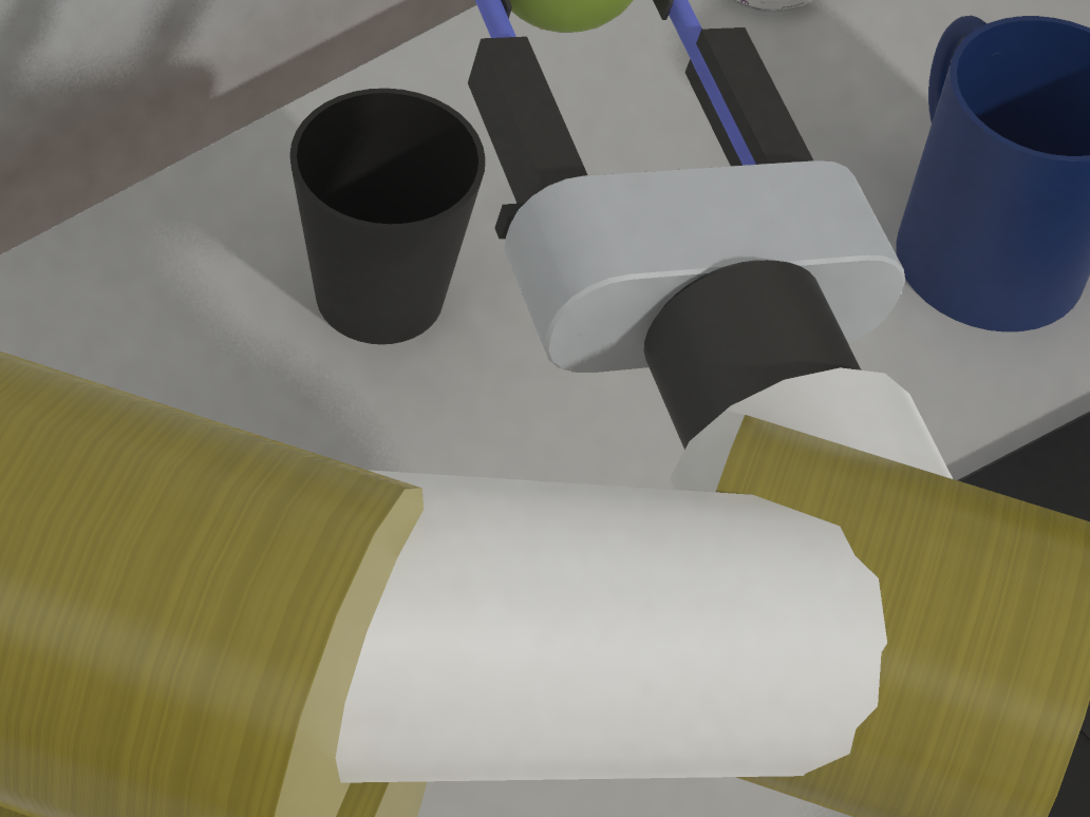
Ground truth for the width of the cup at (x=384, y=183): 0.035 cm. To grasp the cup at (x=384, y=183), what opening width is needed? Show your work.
0.035 cm can't be right, so I'll go by the picture.
Depth ≈ 100.8 cm
Opposite edges: (295, 188), (462, 240)
Size in pixels = √((462 - 295)² + (240 - 188)²) = 175 px
Focal length ≈ 2360 px
Actual size = depth × size in pixels / focal length = 100.8 × 175 / 2360 = 7.5 cm
